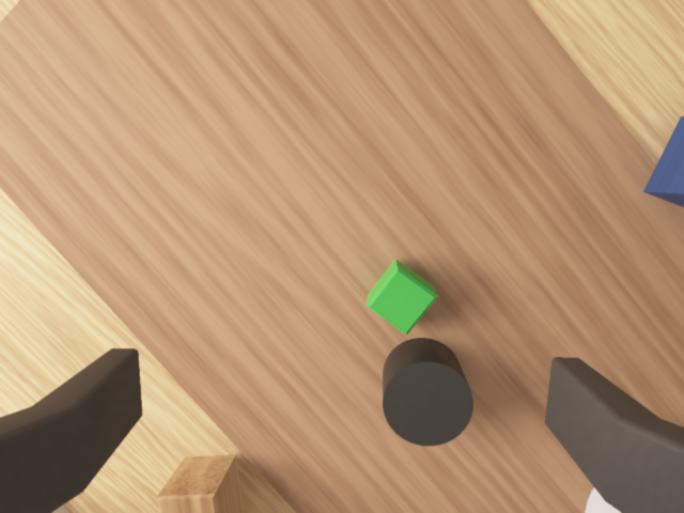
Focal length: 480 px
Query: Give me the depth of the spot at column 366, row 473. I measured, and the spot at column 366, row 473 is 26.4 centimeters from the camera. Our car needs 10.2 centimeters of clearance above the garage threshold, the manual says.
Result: 26.4 centimeters
